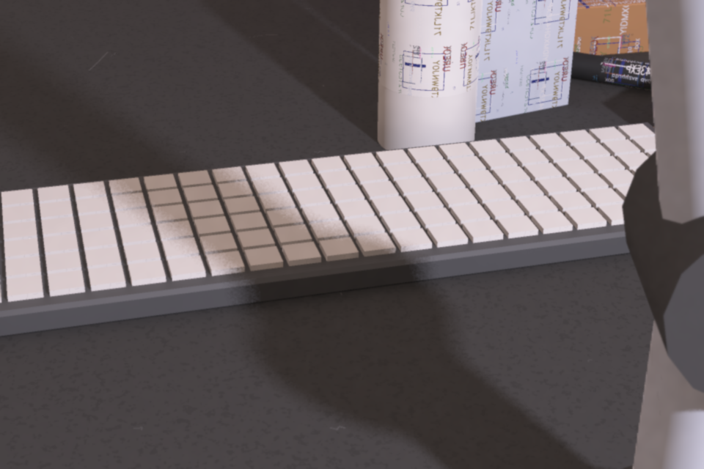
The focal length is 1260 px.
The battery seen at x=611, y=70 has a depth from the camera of 33.6 in.
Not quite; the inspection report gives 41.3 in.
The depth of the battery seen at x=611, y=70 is 41.3 in.
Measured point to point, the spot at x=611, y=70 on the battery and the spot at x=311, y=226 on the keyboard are 14.8 in apart.
